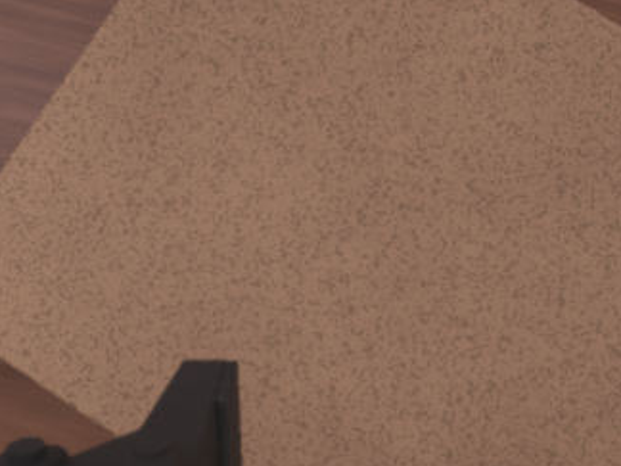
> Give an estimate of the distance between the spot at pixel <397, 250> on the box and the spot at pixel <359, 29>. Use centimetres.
~6.2 centimetres
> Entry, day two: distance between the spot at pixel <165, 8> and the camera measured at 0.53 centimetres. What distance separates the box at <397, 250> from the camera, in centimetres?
Somewhere near 20.9 centimetres.
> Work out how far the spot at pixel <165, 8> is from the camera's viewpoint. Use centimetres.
0.53 centimetres can't be right. It looks like about 22.1 centimetres.
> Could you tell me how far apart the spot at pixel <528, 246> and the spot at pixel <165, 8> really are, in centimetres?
~11.9 centimetres
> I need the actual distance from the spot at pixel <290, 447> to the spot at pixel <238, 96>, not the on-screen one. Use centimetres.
approx 9.5 centimetres
